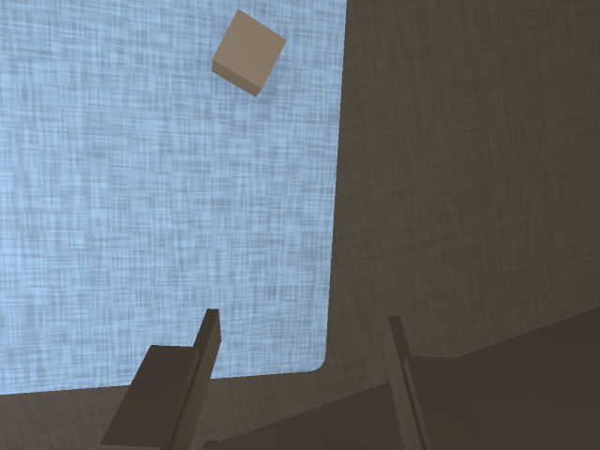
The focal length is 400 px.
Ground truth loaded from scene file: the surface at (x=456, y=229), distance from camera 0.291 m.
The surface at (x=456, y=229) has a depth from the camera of 0.291 m.
